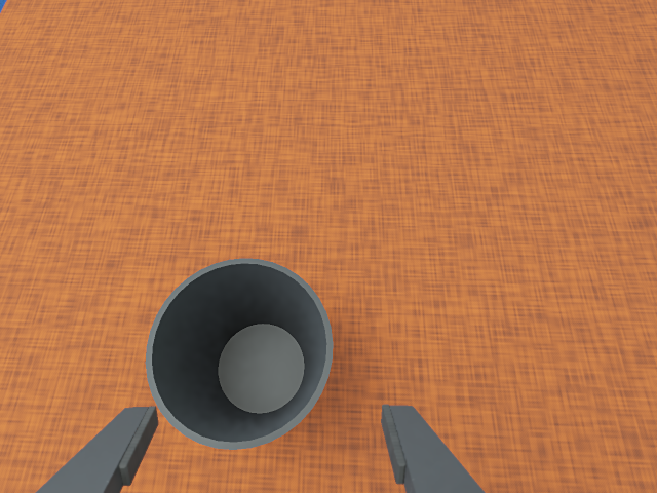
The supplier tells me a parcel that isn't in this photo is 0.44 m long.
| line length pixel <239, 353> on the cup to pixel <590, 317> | 0.239 m |
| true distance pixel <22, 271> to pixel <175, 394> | 0.19 m |
